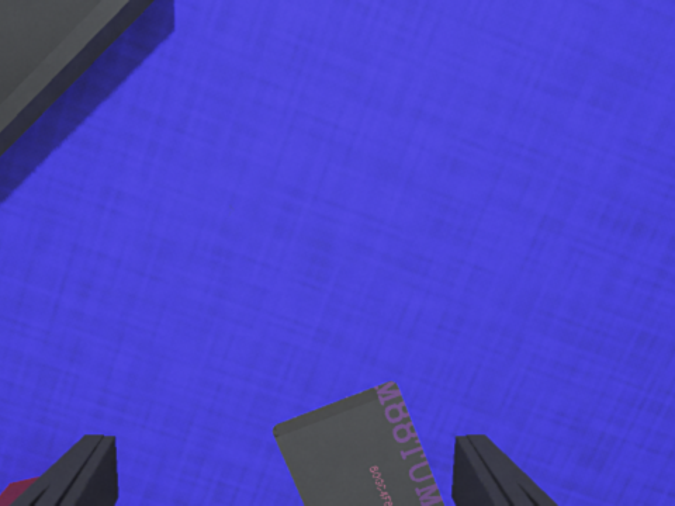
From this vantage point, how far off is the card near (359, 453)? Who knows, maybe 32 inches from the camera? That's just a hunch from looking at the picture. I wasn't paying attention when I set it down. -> 9 inches
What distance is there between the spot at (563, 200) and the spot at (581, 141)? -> 0.9 inches
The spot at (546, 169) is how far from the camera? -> 8.5 inches
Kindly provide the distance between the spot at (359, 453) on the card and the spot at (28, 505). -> 6.3 inches
